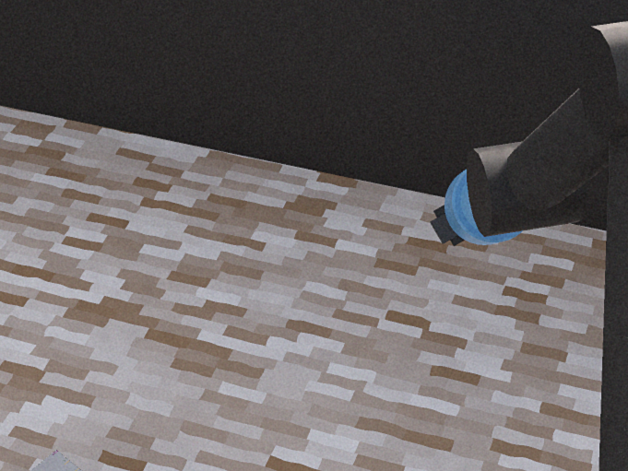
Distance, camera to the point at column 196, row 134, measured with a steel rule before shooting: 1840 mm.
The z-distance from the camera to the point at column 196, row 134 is 1840 mm.
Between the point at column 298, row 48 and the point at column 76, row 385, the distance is 519 mm.
